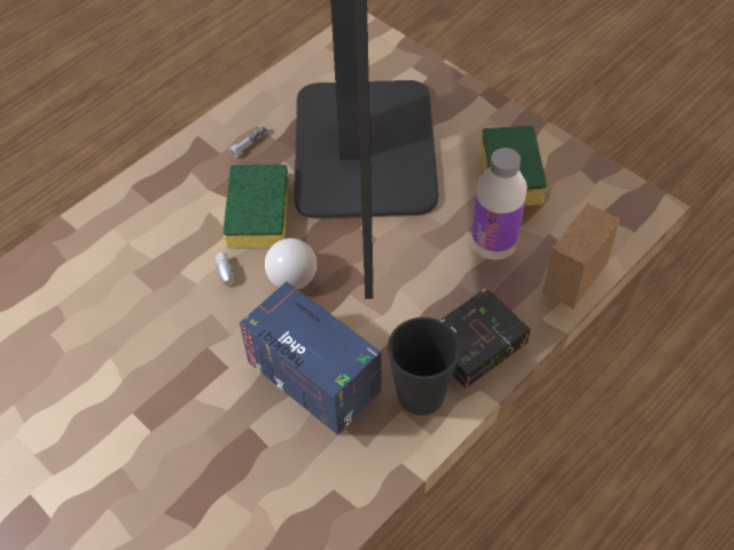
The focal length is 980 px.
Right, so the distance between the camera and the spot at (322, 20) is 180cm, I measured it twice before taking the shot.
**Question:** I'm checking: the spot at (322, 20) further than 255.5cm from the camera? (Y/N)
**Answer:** N

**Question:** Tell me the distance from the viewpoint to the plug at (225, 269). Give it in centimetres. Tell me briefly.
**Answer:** 86cm.

